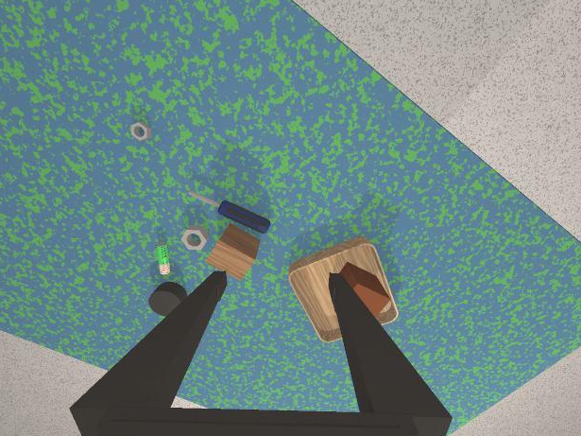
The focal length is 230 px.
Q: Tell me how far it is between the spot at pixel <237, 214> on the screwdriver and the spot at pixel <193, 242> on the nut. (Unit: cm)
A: 9.1
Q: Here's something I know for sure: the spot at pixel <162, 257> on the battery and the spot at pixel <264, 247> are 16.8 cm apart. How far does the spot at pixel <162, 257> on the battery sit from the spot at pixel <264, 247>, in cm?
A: 16.8
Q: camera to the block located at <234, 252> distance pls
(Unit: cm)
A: 31.7
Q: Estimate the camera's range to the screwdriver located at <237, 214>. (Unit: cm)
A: 34
